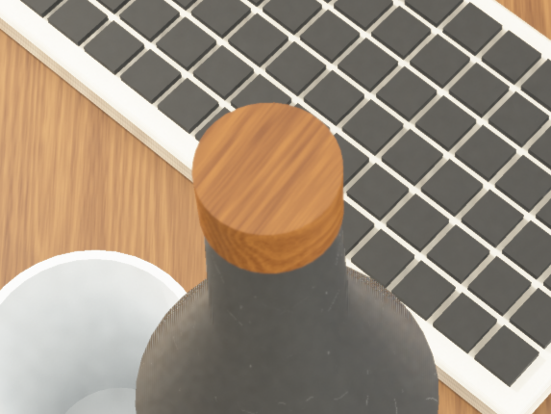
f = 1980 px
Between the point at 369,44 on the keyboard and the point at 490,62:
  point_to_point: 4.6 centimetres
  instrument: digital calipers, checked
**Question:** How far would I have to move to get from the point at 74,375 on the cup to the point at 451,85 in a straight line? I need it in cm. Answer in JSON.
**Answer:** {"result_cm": 17.9}

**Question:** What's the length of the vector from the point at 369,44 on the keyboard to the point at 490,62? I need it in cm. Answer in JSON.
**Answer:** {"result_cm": 4.6}

